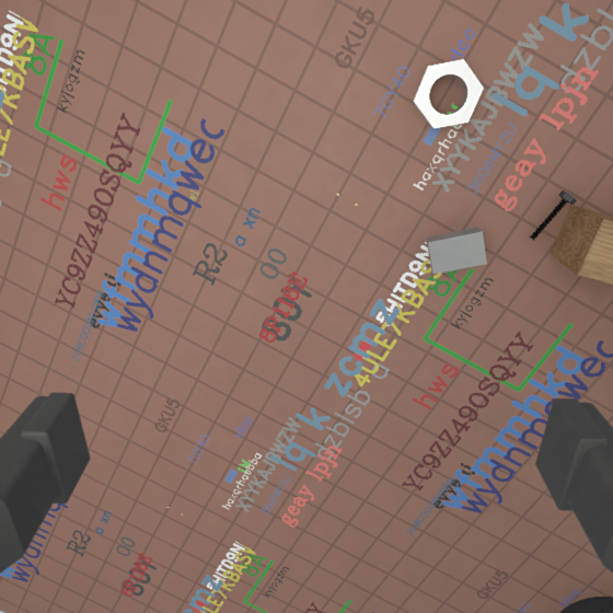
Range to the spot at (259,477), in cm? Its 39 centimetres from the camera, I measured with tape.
39 centimetres
